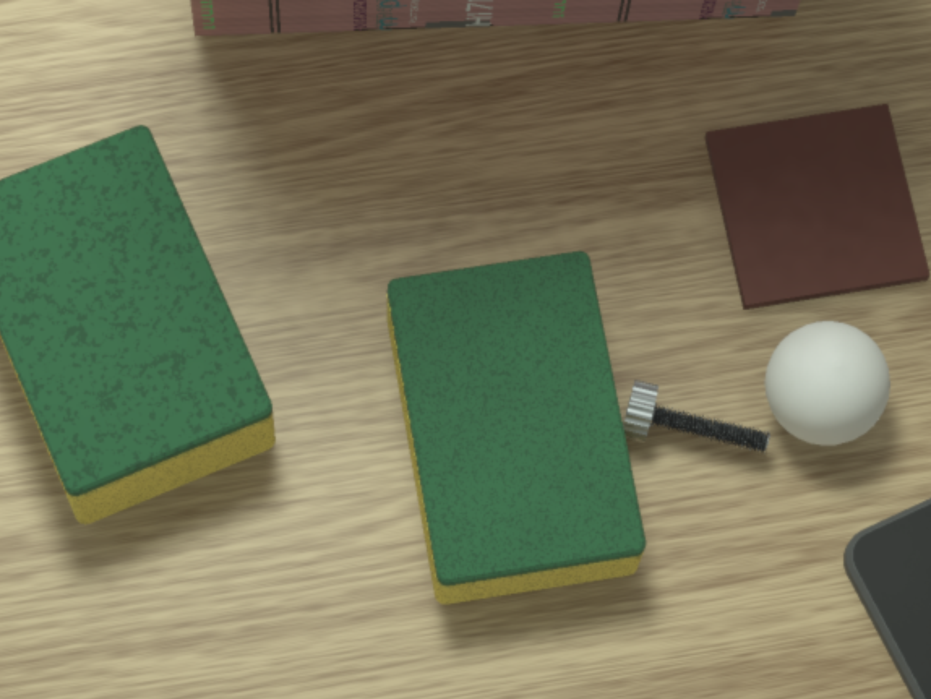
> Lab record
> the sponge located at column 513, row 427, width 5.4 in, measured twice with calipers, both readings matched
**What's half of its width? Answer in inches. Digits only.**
2.7

